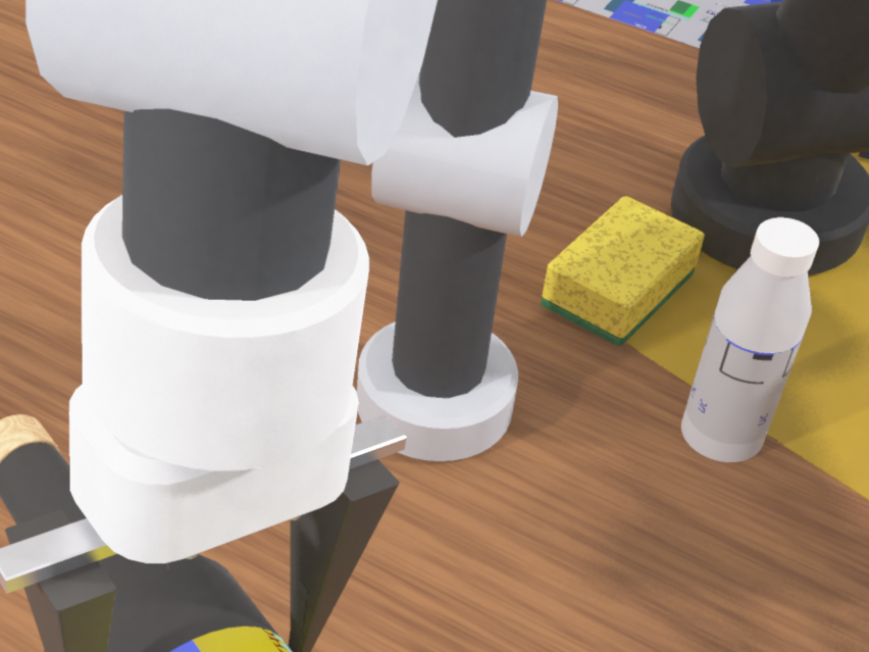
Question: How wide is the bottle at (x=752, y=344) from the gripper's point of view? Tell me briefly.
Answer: About 1.8 inches.

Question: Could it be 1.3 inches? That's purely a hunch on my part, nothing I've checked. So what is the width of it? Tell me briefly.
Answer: The bottle at (x=752, y=344): about 1.8 inches.

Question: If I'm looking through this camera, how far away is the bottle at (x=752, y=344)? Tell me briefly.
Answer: The bottle at (x=752, y=344) sits about 30.3 inches away.

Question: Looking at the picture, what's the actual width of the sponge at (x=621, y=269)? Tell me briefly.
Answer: I'd say 2.5 inches.

